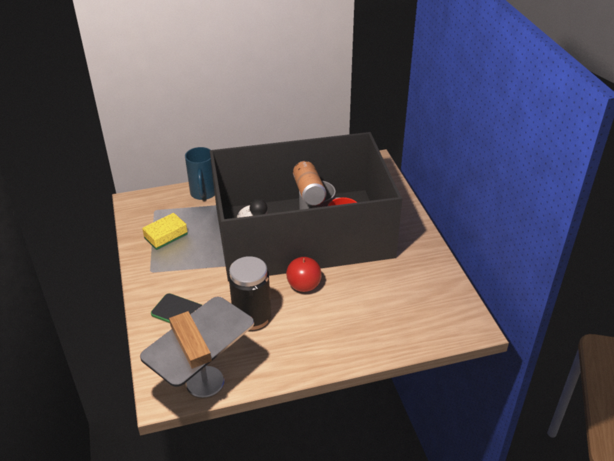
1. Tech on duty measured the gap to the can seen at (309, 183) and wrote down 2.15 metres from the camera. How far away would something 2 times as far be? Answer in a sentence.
It works out to 4.3 metres.
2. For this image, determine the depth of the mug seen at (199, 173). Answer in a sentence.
The camera is separated from the mug seen at (199, 173) by 2.38 metres.
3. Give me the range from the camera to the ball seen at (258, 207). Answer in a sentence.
The depth of the ball seen at (258, 207) is 2.21 metres.
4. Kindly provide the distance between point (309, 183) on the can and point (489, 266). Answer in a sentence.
Taking depth into account, point (309, 183) on the can and point (489, 266) are 0.61 metres apart.
